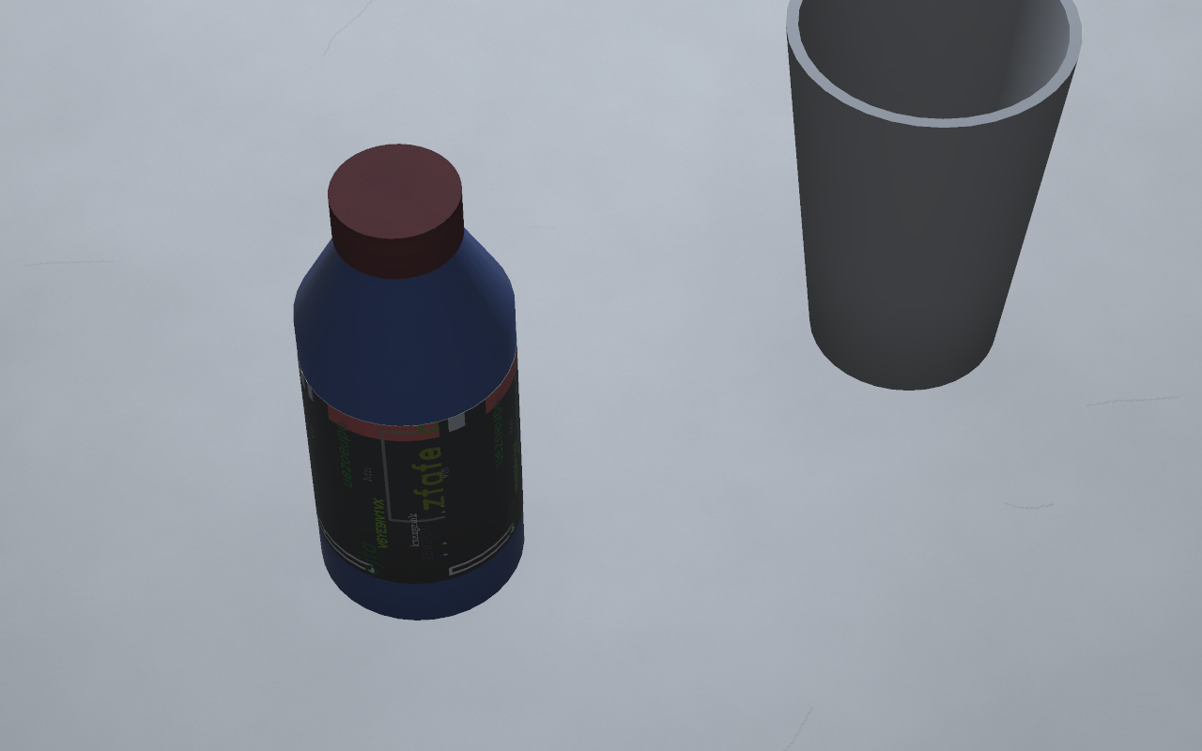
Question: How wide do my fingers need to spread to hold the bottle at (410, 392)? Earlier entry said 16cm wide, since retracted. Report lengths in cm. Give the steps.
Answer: Depth ≈ 69.4 cm
Opposite edges: (301, 387), (518, 376)
Size in pixels = sqrt((518 - 301)^2 + (387 - 376)^2) = 217 px
Focal length ≈ 2970 px
Actual size = depth * size in pixels / focal length = 69.4 * 217 / 2970 = 5.1 cm
